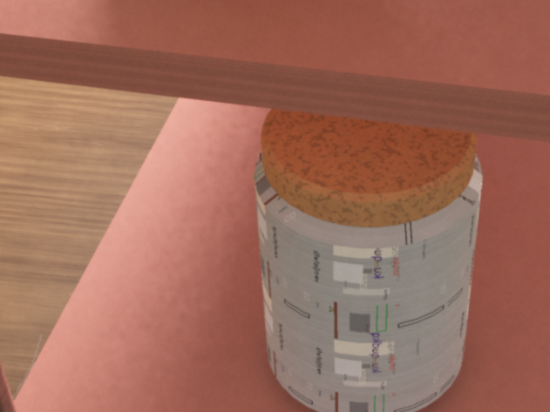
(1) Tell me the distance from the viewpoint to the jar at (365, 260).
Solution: Roughly 38.1 cm.
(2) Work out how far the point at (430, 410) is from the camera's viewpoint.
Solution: Estimated at 44.8 cm.
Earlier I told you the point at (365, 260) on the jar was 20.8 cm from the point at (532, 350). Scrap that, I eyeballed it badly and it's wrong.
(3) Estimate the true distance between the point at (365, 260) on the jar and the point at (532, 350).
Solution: Close to 12.8 cm.
